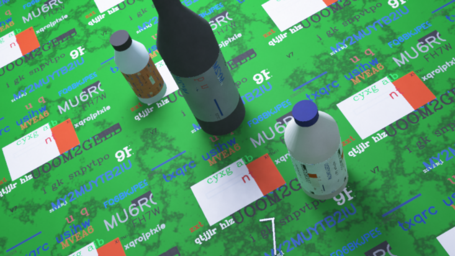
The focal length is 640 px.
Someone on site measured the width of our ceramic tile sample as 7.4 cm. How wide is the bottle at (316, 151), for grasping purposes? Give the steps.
Distance from the camera ≈ 78.4 cm
Edges: (290, 157), (341, 141)
Apparent span = √((341 − 290)² + (157 − 141)²) = 53 px
True span = distance from the camera × apparent span ÷ focal length = 78.4 × 53 ÷ 640 = 6.5 cm
